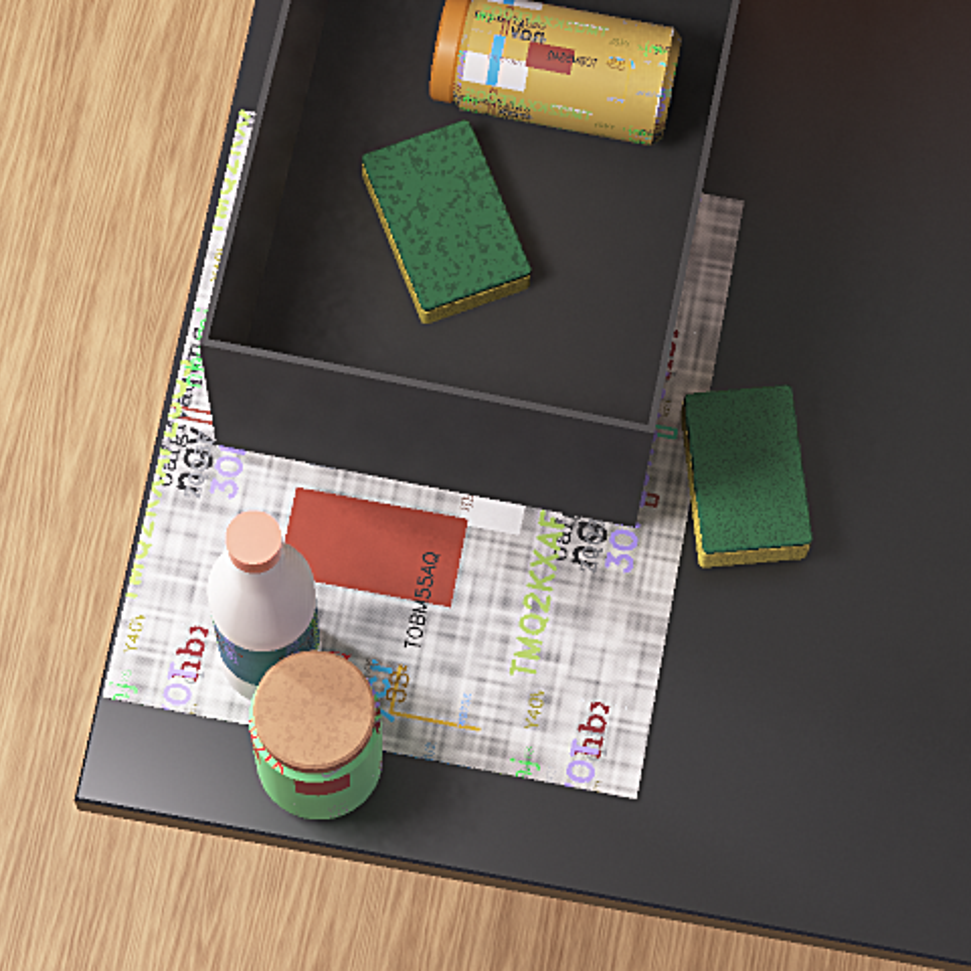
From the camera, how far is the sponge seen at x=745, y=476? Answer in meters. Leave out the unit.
2
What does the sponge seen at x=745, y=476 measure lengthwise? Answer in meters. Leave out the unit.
0.11
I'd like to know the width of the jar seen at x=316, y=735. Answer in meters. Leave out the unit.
0.07
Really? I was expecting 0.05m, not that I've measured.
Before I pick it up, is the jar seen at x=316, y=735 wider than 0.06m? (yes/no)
Yes
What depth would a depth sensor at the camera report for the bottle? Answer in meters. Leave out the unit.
1.83
